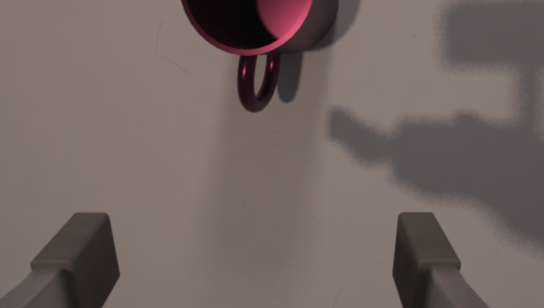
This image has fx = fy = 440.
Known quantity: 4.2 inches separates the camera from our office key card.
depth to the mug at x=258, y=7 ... 12.3 inches.
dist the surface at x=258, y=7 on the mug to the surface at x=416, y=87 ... 4.9 inches.
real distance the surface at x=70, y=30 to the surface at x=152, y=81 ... 3.1 inches.
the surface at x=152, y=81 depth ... 13.9 inches.
